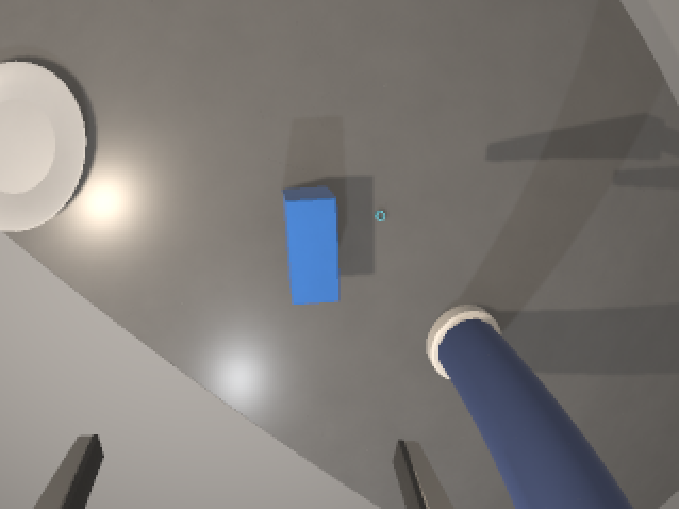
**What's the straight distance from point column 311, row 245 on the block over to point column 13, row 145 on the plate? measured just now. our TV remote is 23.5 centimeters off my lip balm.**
32 centimeters.

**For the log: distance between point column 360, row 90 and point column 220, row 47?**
13.7 centimeters.

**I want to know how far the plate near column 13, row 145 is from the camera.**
37.4 centimeters.

